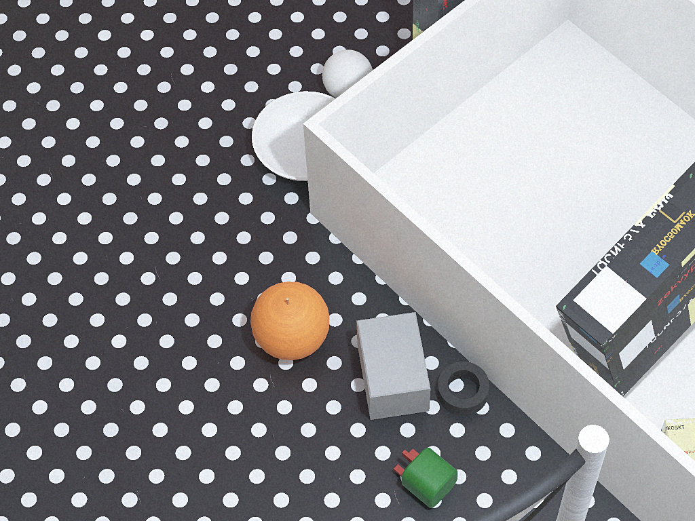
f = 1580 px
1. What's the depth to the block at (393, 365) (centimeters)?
154
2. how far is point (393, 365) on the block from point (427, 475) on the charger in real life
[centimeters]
11
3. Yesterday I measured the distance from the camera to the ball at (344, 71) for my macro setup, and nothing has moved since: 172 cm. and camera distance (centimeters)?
172
